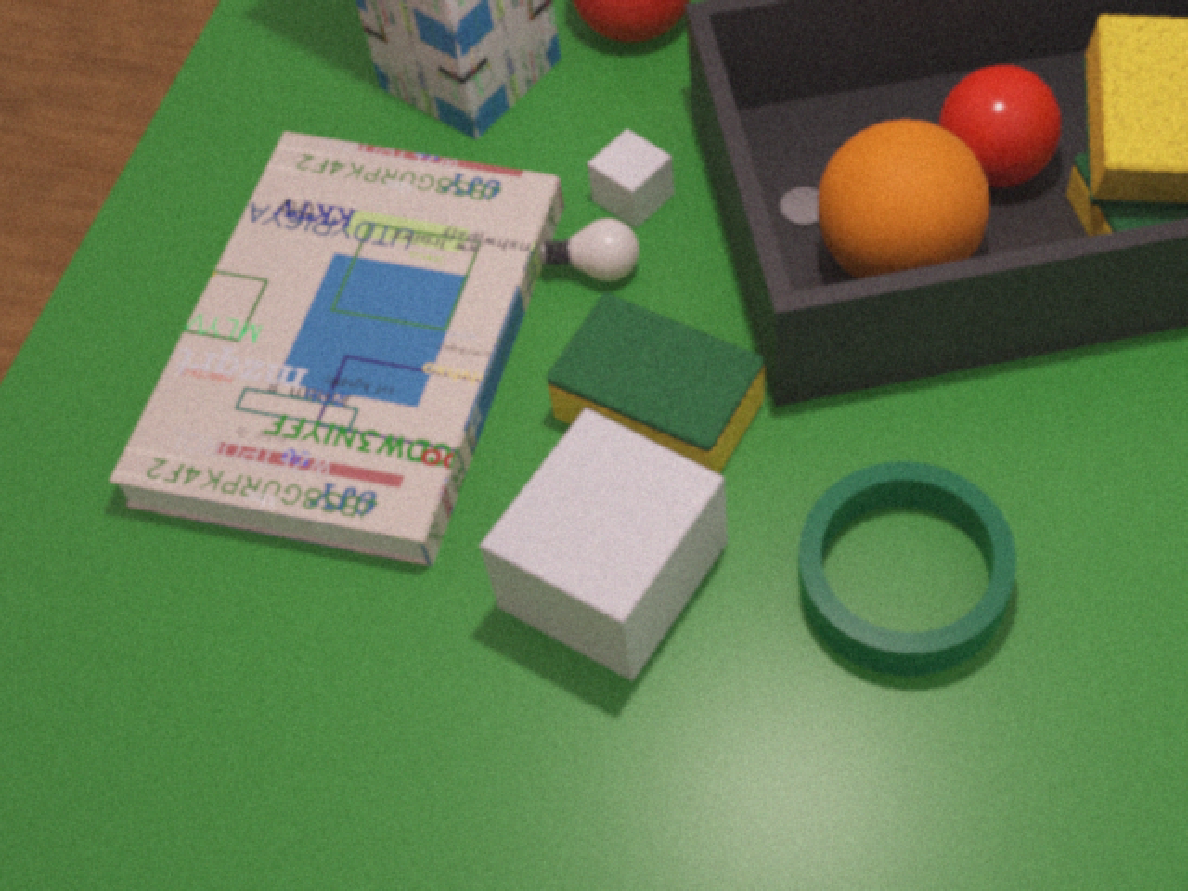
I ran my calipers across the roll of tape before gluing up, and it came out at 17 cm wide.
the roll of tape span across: 17 cm
